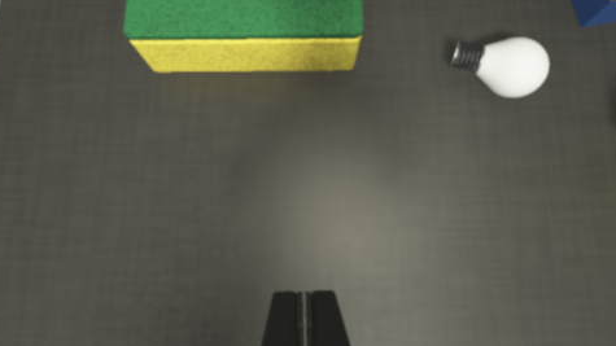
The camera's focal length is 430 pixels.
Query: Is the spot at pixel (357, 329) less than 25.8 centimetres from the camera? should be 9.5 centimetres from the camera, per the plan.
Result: Yes.
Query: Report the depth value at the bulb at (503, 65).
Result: I'd estimate 20.6 centimetres.
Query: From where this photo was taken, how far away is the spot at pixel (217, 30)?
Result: Somewhere near 19.3 centimetres.
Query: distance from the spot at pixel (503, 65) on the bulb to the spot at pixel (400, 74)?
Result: roughly 5.1 centimetres
